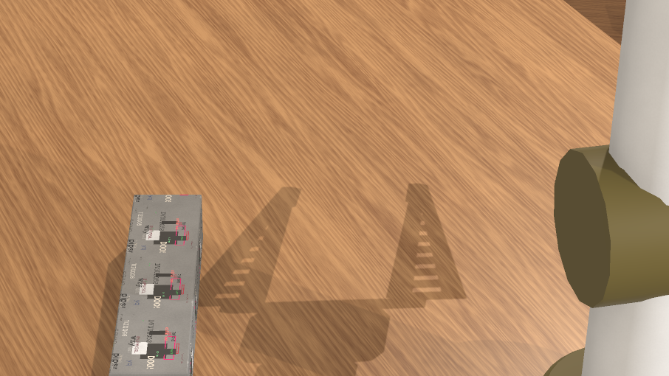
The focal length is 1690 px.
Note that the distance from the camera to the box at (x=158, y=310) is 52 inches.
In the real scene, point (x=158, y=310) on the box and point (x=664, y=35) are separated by 19 inches, point to point.
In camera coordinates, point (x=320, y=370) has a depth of 53 inches.
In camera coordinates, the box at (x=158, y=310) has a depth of 52 inches.
